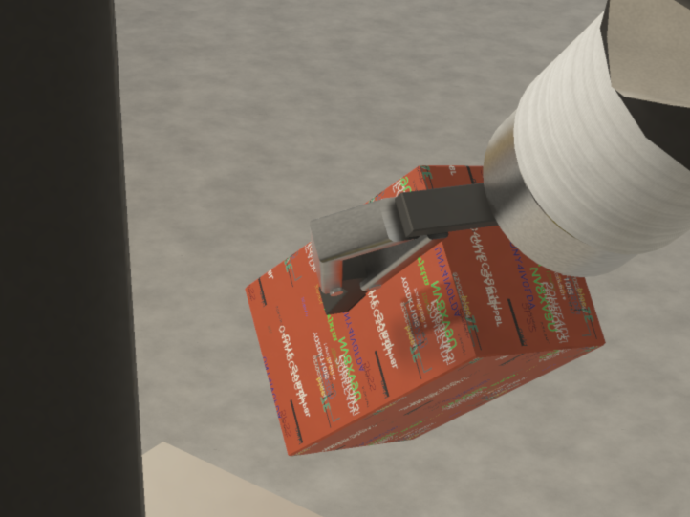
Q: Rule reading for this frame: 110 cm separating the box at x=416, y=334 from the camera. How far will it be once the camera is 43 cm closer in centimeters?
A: 67 cm
